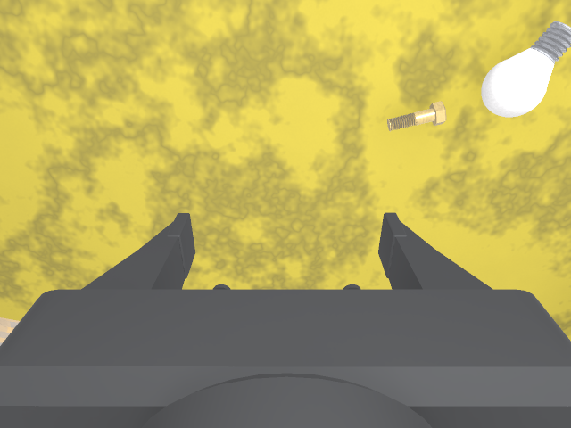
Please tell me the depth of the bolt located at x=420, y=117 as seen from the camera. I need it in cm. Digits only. 17.4
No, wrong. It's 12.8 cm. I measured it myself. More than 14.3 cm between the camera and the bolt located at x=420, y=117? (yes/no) no
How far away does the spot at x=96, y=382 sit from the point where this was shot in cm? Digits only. 5.4
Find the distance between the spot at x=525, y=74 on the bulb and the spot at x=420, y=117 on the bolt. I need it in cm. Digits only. 3
